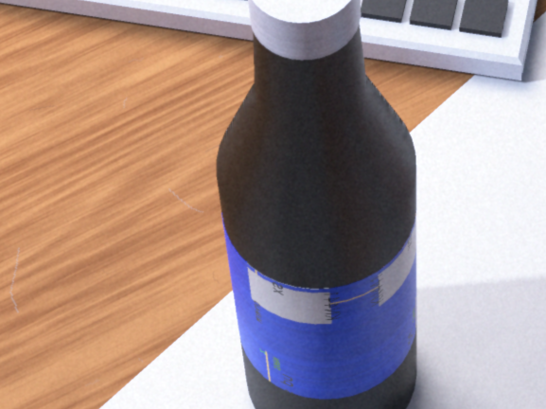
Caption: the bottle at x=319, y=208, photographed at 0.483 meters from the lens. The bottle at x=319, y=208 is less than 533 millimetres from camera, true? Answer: yes
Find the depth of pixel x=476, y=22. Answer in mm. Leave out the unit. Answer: 630
